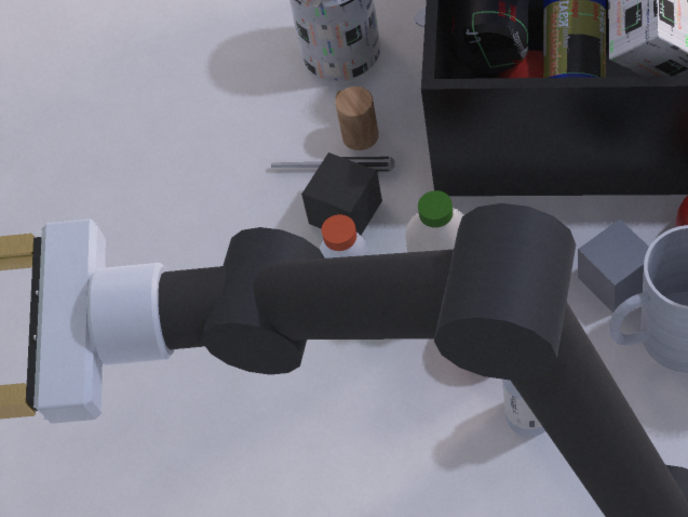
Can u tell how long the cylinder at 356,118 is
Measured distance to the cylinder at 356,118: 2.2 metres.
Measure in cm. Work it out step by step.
Distance from the camera = 220.0 cm (as stated)
Edge pixels: (351, 86), (362, 149)
Span in the image = sqrt((362 - 351)^2 + (149 - 86)^2) = 64 px
Focal length: about 1690 px
True span = distance from the camera * span in the image / focal length = 220.0 * 64 / 1690 = 8.3 cm
